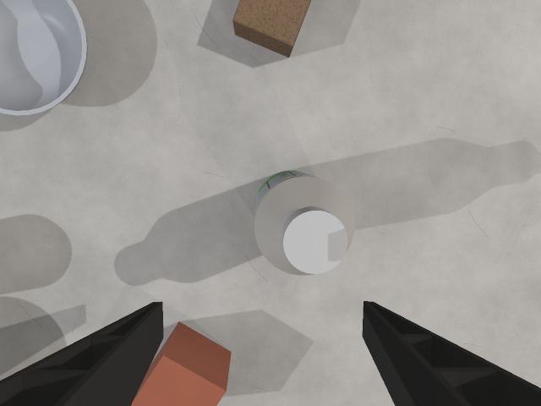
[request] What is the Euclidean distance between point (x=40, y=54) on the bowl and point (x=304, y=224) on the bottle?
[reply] 9.4 in.
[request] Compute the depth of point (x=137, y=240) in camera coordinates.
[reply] 11.2 in.
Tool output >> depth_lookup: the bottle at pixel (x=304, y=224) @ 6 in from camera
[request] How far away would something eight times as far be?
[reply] 48 in.
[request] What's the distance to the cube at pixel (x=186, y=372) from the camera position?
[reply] 9 in.
